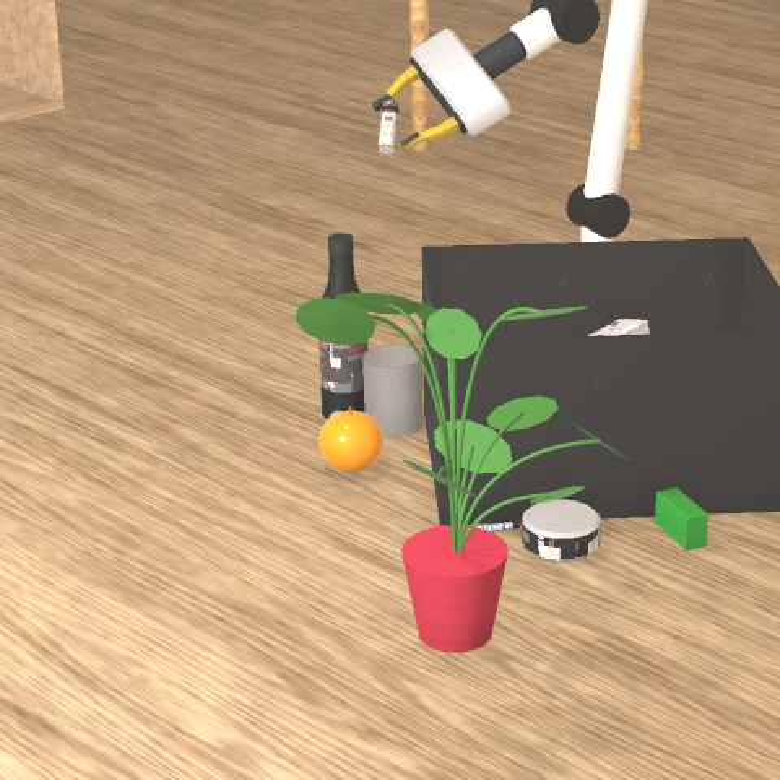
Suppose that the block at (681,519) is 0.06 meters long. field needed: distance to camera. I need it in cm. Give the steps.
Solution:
Physical span = 6.0 cm (given)
Edge pixels: (657, 498), (706, 540)
Apparent span = sqrt((706 - 657)^2 + (540 - 498)^2) = 65 px
Focal length: about 1910 px
Depth = focal length * physical span / apparent span = 1910 * 6.0 / 65 = 176.3 cm
